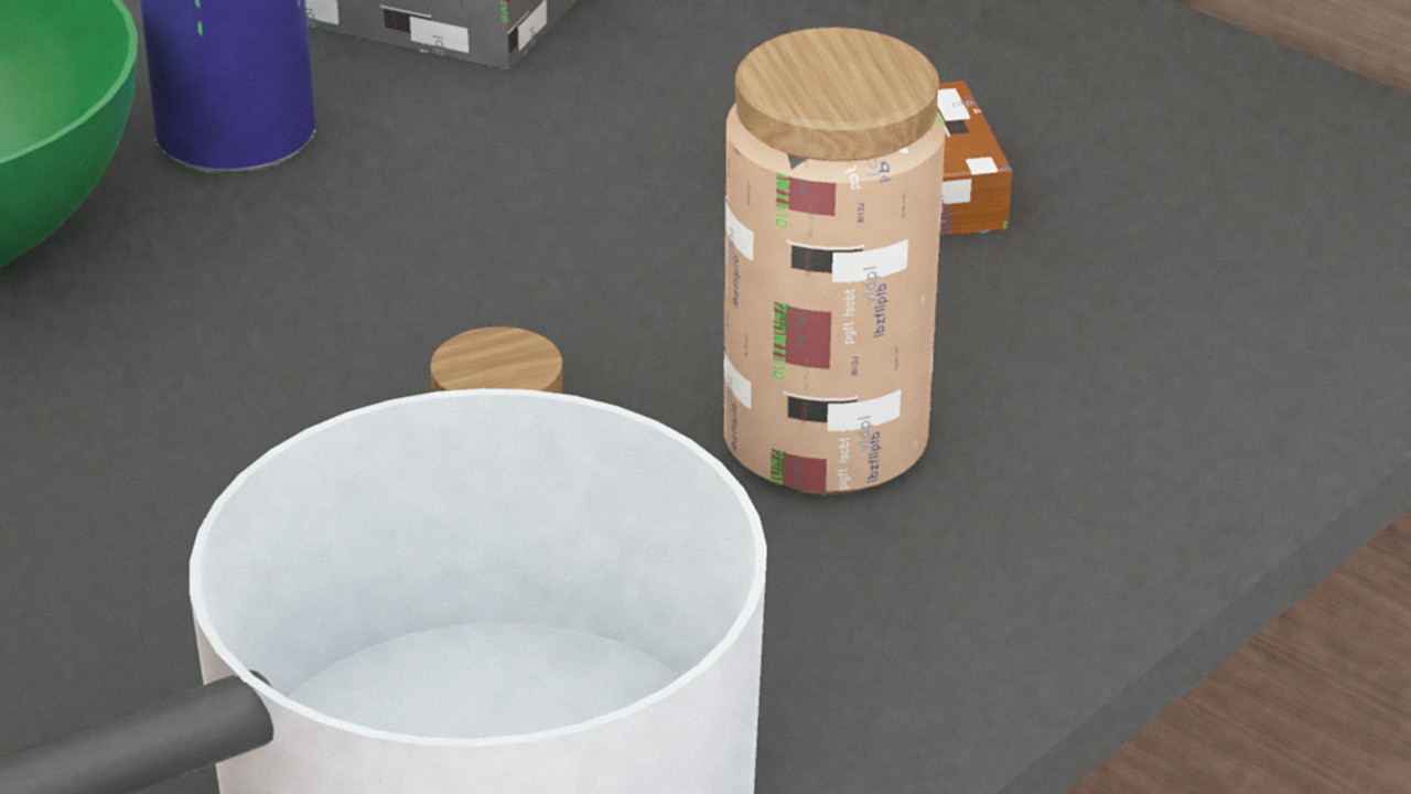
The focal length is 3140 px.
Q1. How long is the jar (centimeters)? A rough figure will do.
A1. I'd say 16 centimetres.

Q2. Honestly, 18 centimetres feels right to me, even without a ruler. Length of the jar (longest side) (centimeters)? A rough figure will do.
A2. Approximately 16 centimetres.

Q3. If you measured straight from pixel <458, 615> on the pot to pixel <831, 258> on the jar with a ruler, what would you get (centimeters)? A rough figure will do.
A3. Just about 17 centimetres.

